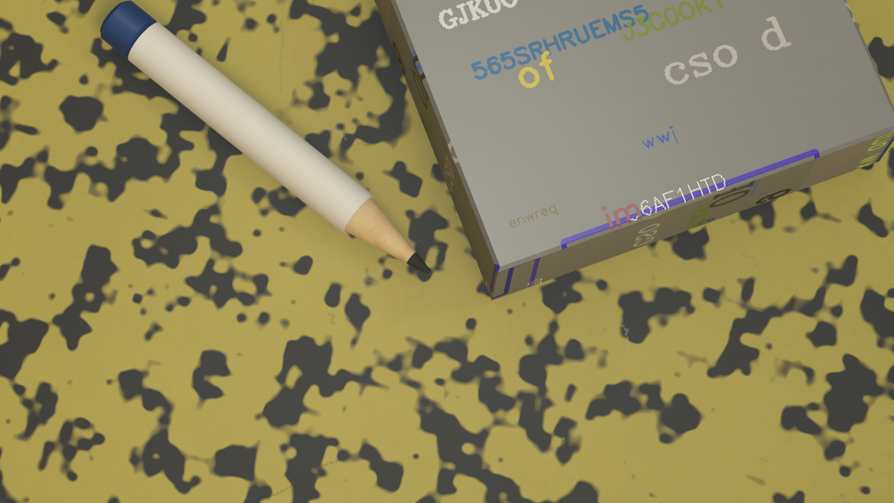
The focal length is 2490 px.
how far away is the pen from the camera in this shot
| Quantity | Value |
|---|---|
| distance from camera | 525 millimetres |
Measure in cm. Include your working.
Depth: about 52.5 cm (from the question)
So the depth is 52.5 cm.
